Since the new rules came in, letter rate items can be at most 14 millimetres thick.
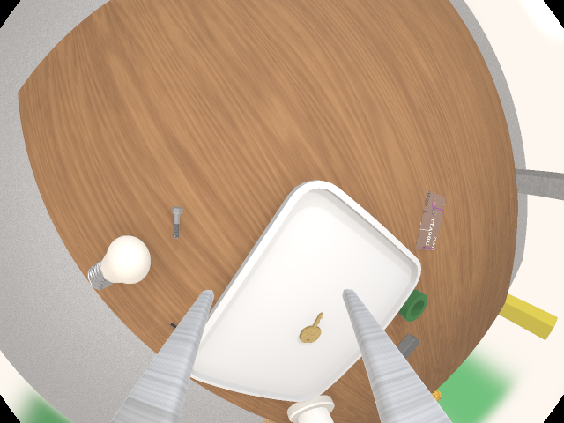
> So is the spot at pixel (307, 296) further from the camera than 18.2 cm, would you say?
Yes
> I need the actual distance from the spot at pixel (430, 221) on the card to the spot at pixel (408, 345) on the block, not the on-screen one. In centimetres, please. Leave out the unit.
22.8
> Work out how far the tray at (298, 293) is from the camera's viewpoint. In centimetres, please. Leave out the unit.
21.8
